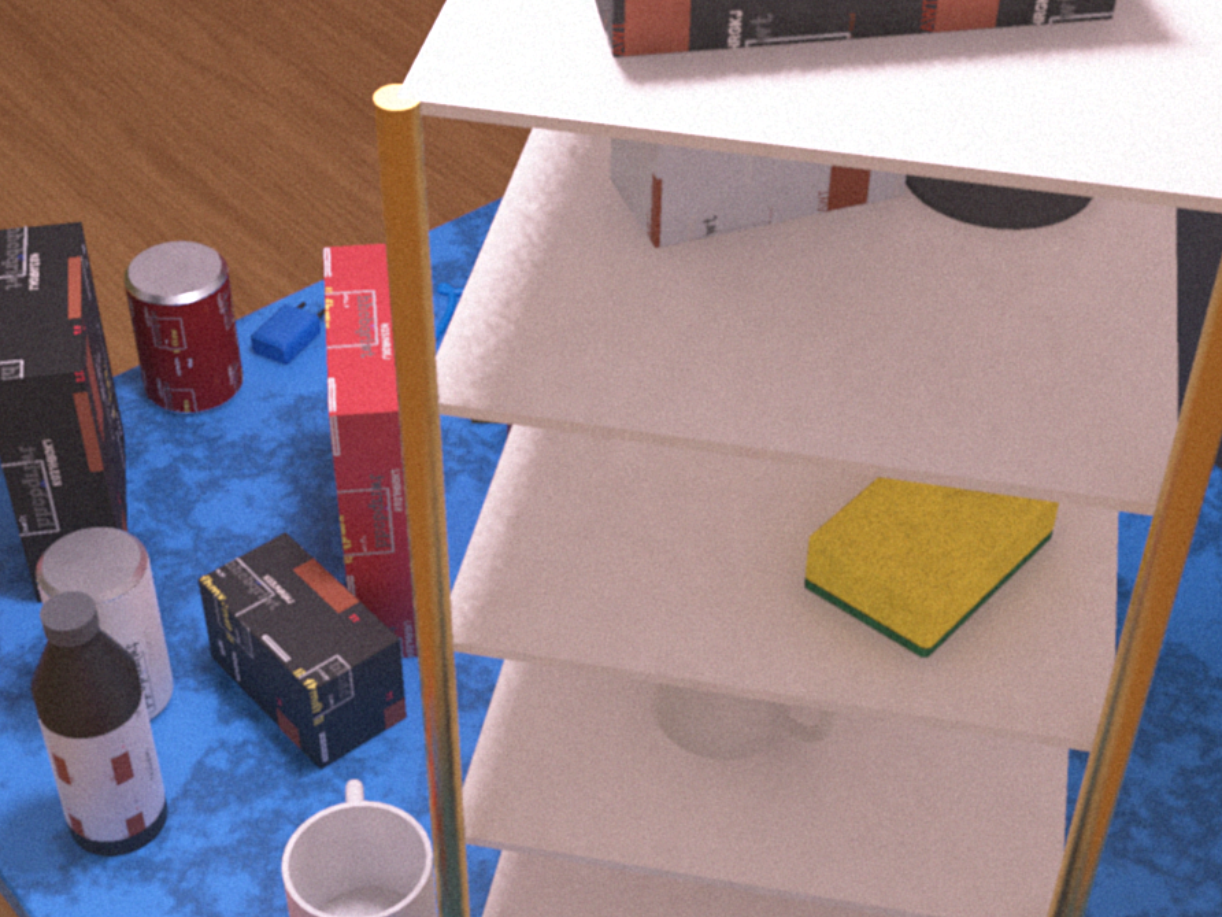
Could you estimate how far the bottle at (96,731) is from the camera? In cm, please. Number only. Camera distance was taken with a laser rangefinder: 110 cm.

110

